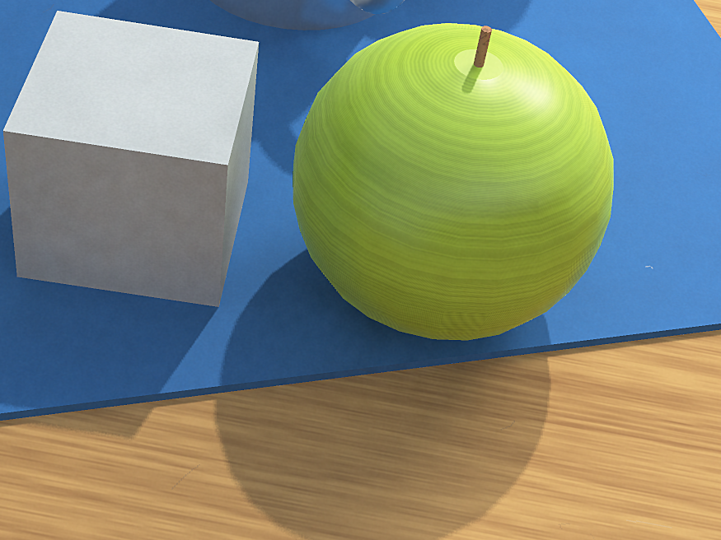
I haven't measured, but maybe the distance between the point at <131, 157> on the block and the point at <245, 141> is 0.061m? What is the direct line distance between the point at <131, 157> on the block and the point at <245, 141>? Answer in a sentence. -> As the crow flies, the point at <131, 157> on the block to the point at <245, 141> is 0.048m.
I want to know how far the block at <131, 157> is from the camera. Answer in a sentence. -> The depth at the block at <131, 157> is 0.315m.
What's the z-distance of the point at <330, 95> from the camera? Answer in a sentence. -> Along the camera's viewing axis, the point at <330, 95> is 0.321m out.
